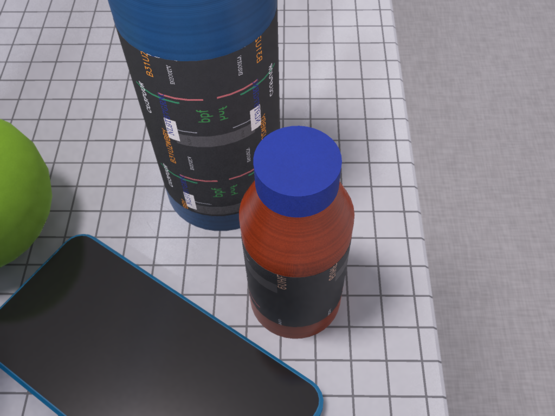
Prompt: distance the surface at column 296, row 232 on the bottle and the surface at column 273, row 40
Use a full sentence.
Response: Measured in 3D, the distance from the surface at column 296, row 232 on the bottle to the surface at column 273, row 40 is 7.8 centimetres.

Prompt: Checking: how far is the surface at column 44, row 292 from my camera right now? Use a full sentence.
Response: The z-distance from the camera to the surface at column 44, row 292 is 29 centimetres.

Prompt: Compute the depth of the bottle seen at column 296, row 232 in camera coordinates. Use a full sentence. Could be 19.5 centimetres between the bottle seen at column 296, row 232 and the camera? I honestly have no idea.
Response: The distance from the camera to the bottle seen at column 296, row 232 is 21.1 centimetres.

